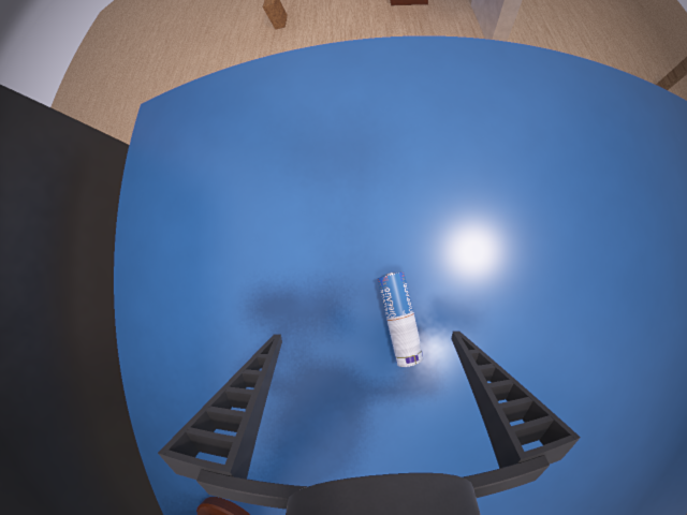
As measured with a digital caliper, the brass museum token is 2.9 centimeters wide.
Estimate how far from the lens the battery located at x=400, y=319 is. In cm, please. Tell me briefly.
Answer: Maybe 19.8 cm.
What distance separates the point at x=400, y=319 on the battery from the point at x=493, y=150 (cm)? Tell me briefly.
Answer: About 16.5 cm, straight-line.
